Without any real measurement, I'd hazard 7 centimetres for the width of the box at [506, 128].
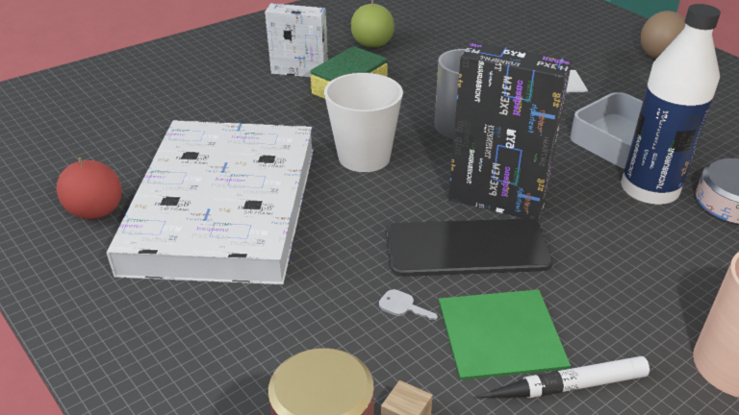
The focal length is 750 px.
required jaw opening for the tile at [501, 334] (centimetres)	10
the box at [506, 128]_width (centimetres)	10
